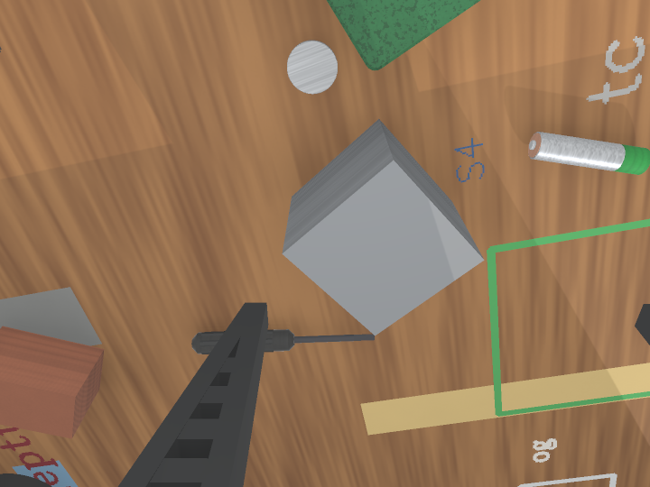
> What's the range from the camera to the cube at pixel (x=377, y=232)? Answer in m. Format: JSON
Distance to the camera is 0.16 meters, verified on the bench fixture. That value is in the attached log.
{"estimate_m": 0.16}
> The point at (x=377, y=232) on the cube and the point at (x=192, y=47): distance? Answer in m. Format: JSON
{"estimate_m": 0.098}
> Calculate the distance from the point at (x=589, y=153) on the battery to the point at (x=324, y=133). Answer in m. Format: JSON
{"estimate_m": 0.103}
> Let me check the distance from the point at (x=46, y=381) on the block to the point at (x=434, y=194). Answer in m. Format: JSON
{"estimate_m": 0.195}
